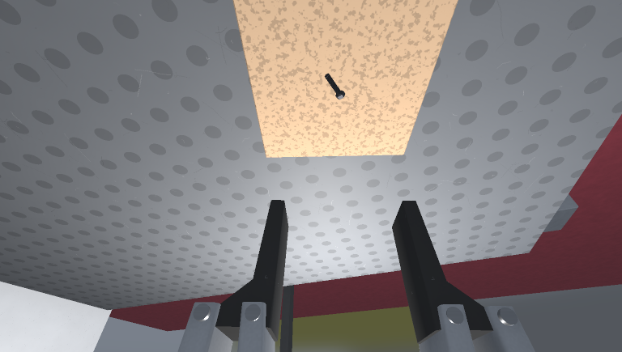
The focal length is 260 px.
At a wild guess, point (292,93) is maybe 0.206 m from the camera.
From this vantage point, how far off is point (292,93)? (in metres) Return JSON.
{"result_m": 0.198}
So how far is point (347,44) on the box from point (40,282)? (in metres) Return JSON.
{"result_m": 0.782}
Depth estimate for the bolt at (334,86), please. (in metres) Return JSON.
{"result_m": 0.189}
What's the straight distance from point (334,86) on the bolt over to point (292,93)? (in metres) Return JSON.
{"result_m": 0.033}
